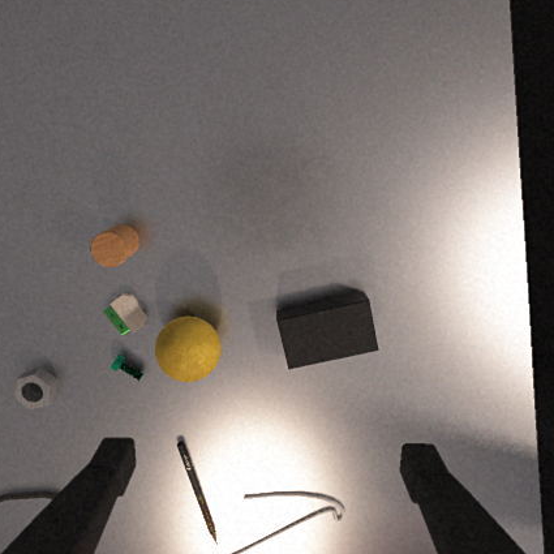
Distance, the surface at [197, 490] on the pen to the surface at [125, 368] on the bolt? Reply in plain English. ~147 mm
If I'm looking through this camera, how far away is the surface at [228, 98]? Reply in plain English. The depth is 426 mm.
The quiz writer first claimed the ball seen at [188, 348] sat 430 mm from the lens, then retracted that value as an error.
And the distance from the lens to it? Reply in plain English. 419 mm or so.
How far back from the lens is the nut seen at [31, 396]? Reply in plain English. 477 mm.
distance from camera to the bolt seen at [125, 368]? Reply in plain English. The depth is 468 mm.
